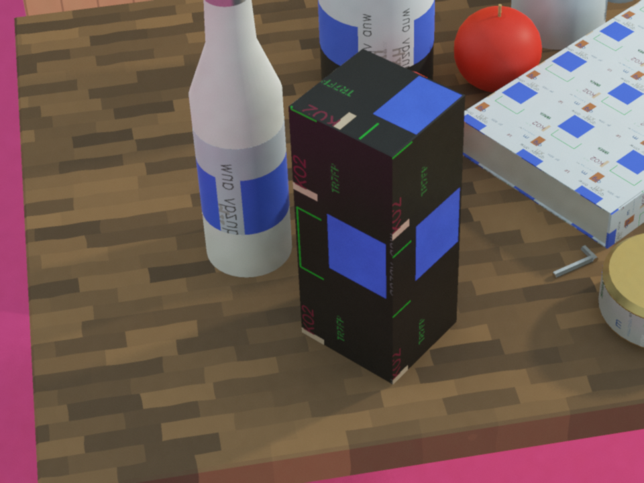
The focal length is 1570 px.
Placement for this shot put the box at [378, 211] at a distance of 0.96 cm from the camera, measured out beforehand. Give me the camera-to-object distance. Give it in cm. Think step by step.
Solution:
0.96 cm can't be right, so I'll go by the picture.
Physical size ≈ 10.2 cm
Opposite edges: (294, 213), (459, 219)
Size in the image = √((459 - 294)² + (219 - 213)²) = 165 px
Depth = focal length × physical size / size in the image = 1570 × 10.2 / 165 = 97.1 cm
